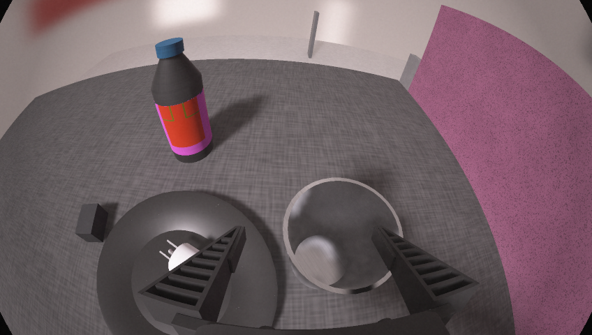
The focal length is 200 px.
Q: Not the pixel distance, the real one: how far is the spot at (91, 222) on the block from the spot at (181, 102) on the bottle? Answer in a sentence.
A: From the spot at (91, 222) on the block to the spot at (181, 102) on the bottle it is 17.5 cm.
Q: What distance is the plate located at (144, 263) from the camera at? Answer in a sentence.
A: Relative to the camera, the plate located at (144, 263) sits at a depth of 15.1 cm.
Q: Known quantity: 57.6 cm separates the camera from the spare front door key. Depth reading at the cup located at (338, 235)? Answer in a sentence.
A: The cup located at (338, 235) has a depth from the camera of 19.5 cm.
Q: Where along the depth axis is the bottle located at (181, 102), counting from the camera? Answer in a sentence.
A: The z-distance from the camera to the bottle located at (181, 102) is 18.1 cm.
